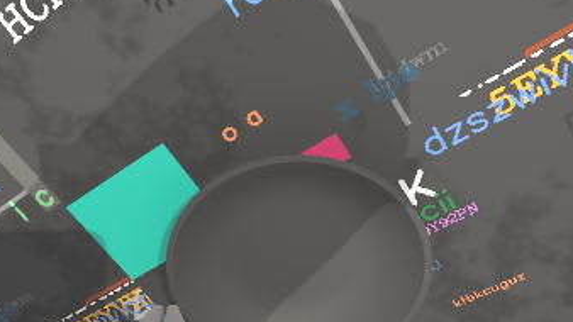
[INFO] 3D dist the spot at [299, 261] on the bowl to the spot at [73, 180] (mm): 111
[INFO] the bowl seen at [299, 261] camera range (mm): 256
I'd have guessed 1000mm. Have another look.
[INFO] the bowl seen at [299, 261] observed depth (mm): 256
